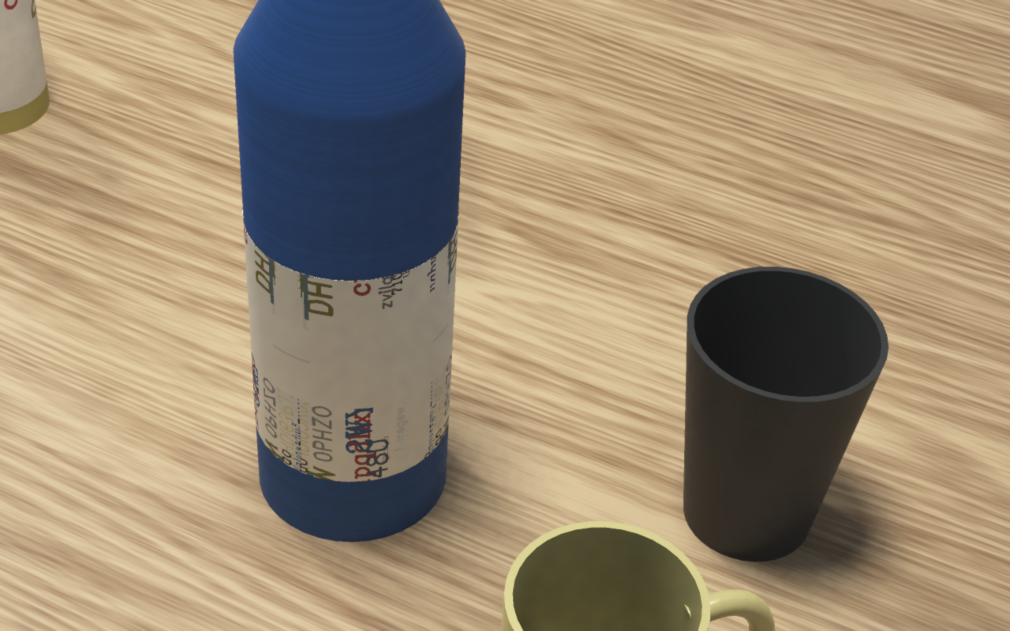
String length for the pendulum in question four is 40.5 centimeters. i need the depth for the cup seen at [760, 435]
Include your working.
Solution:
Real size ≈ 7.5 cm
Endpoints: (685, 412), (860, 416)
Size in pixels = √((860 - 685)² + (416 - 412)²) = 175 px
Focal length ≈ 1690 px
Distance = focal length × real size / size in pixels = 1690 × 7.5 / 175 = 72.4 cm
